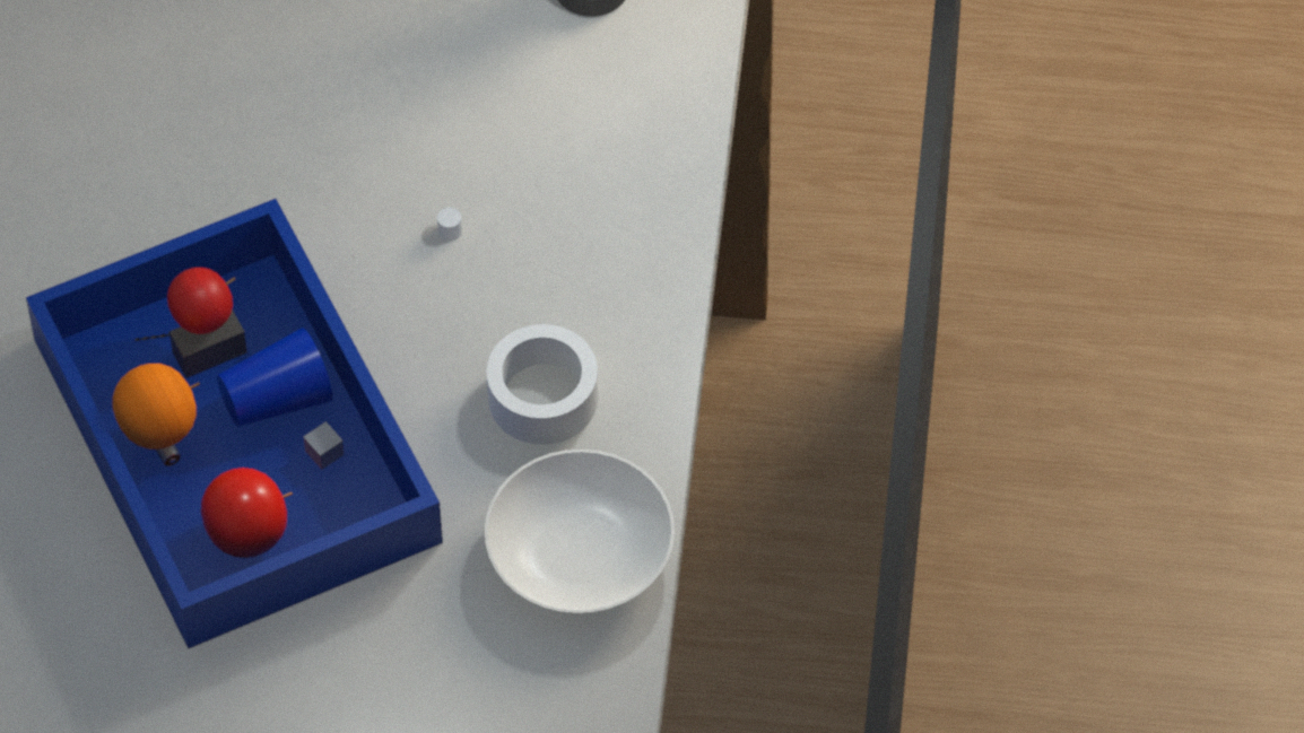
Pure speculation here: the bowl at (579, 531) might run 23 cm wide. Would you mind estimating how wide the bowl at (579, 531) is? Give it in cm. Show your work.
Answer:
Depth ≈ 487.1 cm
Endpoints: (485, 531), (674, 531)
Size in pixels = 674 - 485 = 189 px
Focal length ≈ 5230 px
Actual size = depth * size in pixels / focal length = 487.1 * 189 / 5230 = 17.6 cm
